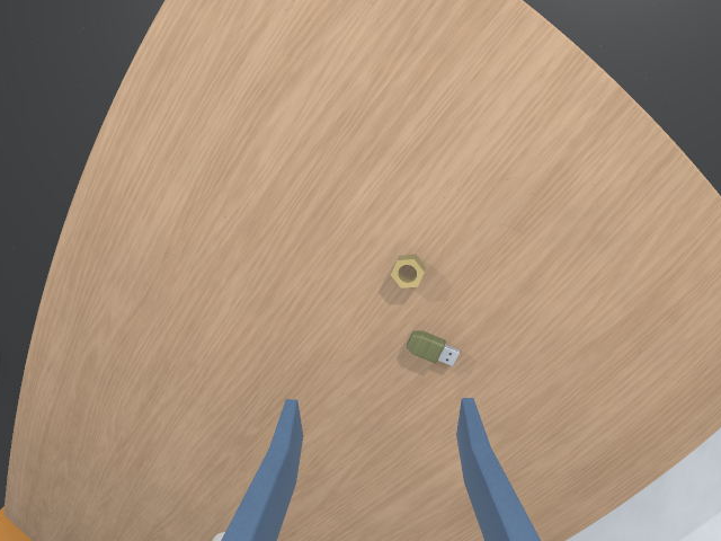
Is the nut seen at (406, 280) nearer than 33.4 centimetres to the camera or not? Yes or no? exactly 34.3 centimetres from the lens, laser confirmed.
No.

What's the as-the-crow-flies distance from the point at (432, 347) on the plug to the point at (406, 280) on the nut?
5.5 centimetres

